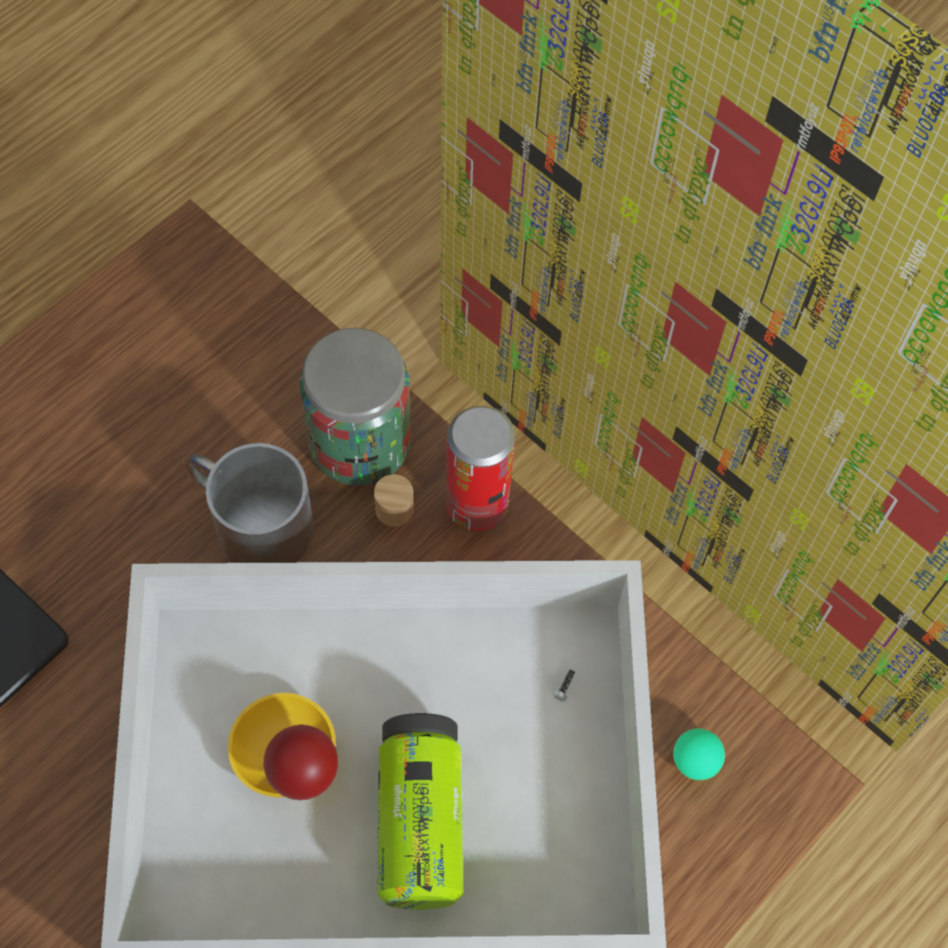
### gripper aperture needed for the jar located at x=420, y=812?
about 0.06 m

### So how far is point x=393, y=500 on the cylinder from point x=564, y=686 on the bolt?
about 0.21 m

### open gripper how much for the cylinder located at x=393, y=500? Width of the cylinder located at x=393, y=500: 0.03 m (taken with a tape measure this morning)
0.03 m

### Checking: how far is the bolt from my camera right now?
about 1.28 m

